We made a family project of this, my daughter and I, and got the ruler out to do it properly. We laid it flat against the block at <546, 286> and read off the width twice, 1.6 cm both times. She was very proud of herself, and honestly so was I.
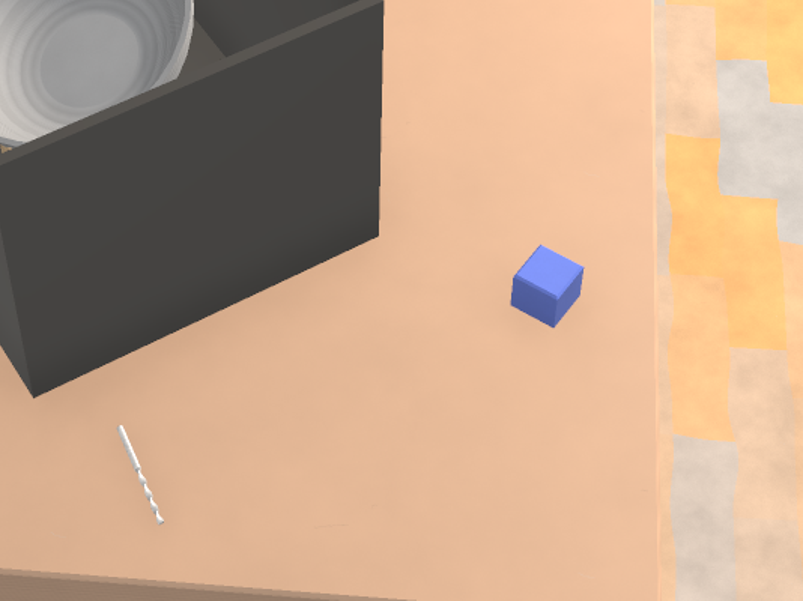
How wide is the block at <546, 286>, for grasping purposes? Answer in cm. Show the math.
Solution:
Actual size ≈ 1.6 cm, as given
No estimate is needed, so the answer is 1.6 cm.
